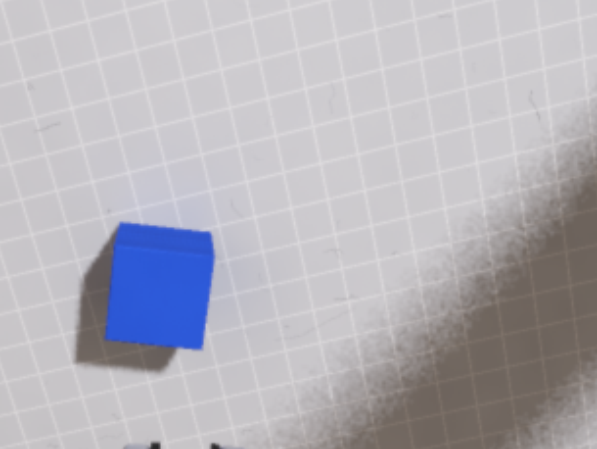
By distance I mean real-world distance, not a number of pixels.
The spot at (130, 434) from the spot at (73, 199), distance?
85 mm.
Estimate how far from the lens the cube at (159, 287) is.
256 mm.
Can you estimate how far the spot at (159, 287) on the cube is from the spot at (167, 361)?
47 mm.
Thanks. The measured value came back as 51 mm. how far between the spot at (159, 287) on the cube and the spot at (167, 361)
51 mm.
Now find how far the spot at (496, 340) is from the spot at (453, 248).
40 mm.
